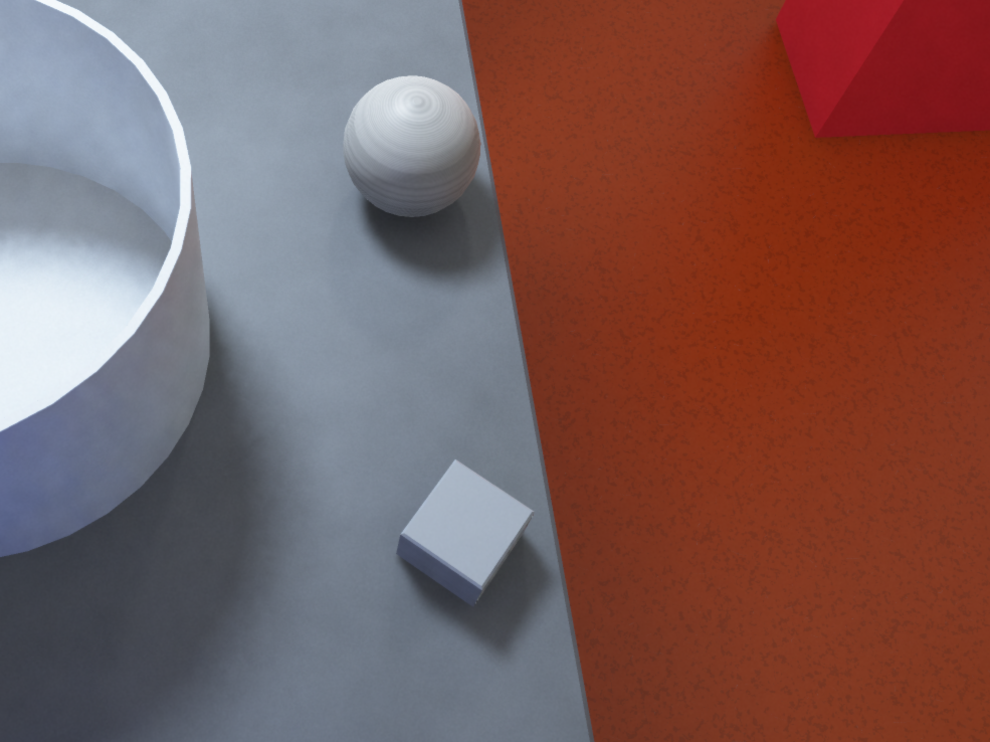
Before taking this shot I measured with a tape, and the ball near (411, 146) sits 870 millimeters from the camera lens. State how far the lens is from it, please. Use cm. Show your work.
Depth = 87.0 cm (from the question)
There's nothing to calculate: the depth is 87.0 cm.
